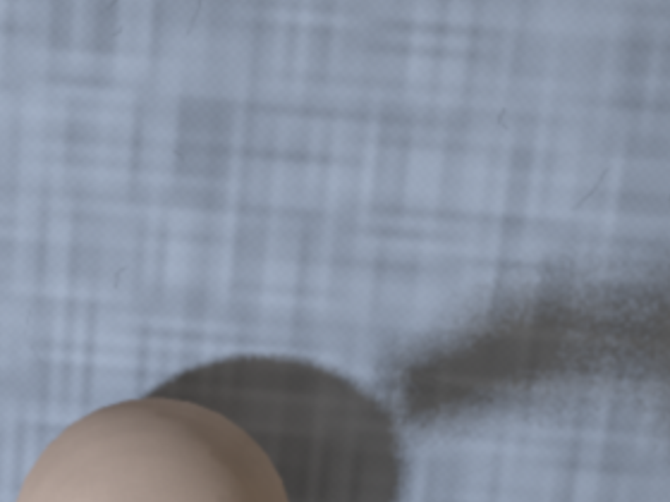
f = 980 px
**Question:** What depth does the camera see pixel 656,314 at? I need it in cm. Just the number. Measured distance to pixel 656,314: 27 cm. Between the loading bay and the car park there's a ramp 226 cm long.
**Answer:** 27

